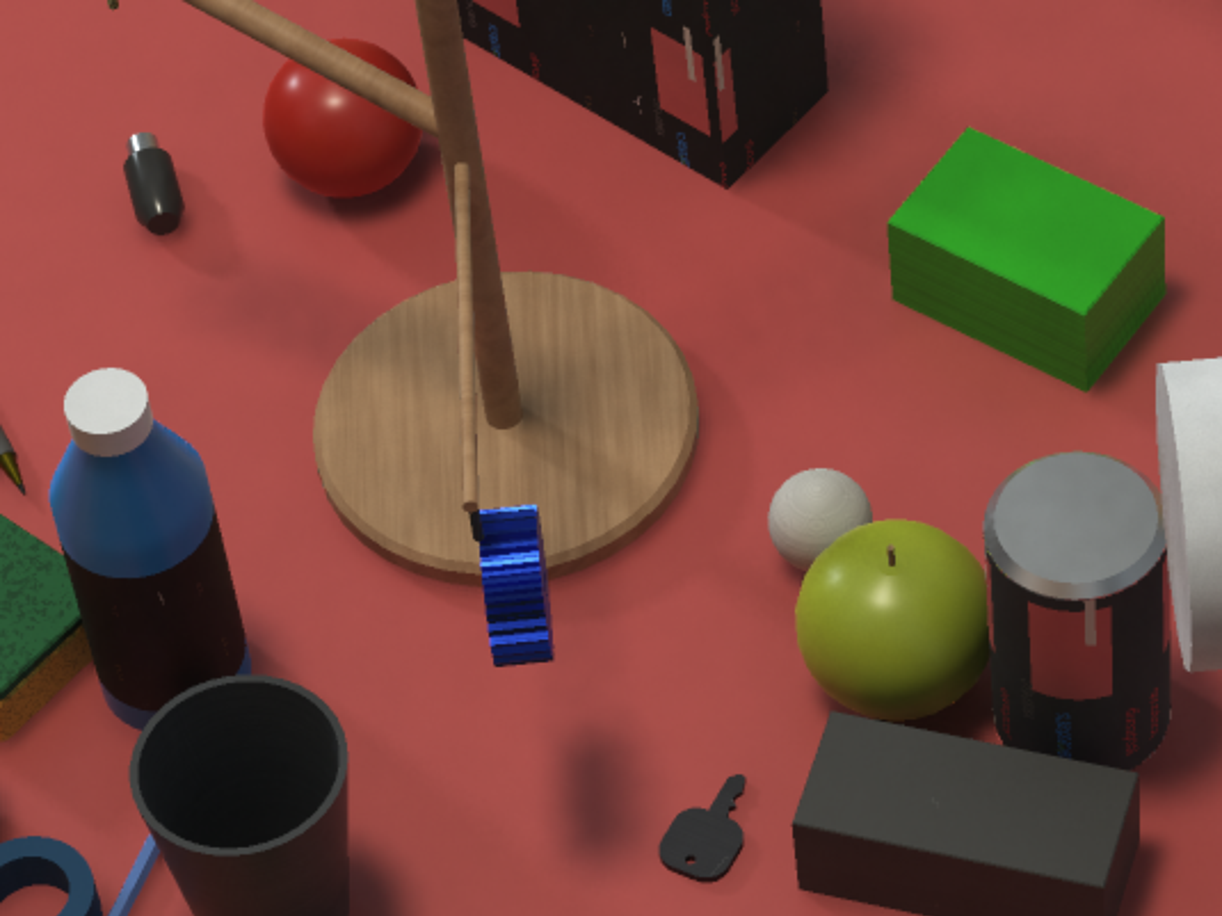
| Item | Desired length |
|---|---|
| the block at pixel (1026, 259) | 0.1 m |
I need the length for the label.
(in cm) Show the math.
Distance from the camera ≈ 209.9 cm
Opposite edges: (908, 200), (1146, 315)
Apparent span = √((1146 - 908)² + (315 - 200)²) = 264 px
Focal length ≈ 5380 px
Actual span = distance from the camera · apparent span / focal length = 209.9 · 264 / 5380 = 10.3 cm
